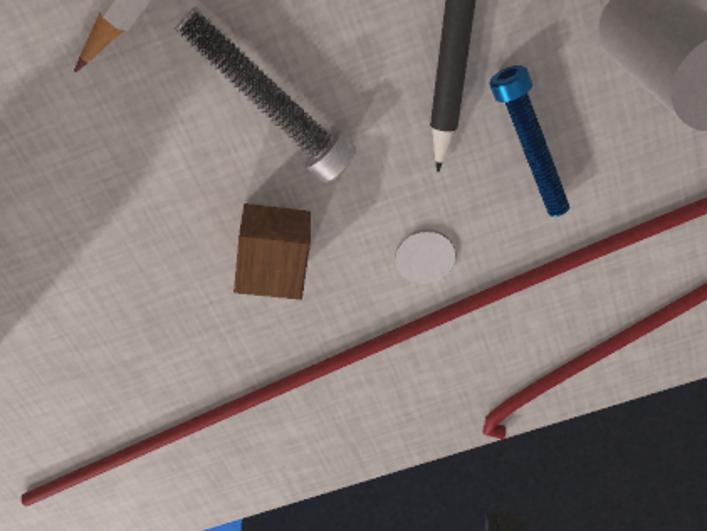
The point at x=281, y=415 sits 318 mm from the camera.
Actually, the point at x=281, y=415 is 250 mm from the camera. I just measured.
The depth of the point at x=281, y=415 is 250 mm.
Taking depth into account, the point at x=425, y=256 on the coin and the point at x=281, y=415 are 72 mm apart.
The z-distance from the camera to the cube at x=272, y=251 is 199 mm.
